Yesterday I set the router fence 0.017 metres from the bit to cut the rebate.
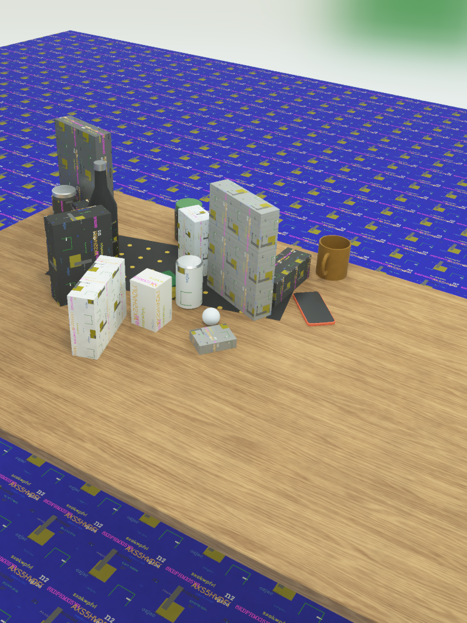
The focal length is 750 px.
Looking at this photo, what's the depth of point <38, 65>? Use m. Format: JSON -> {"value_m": 6.46}
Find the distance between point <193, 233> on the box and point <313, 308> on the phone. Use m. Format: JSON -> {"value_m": 0.36}
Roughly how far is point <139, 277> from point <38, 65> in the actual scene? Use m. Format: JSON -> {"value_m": 5.36}
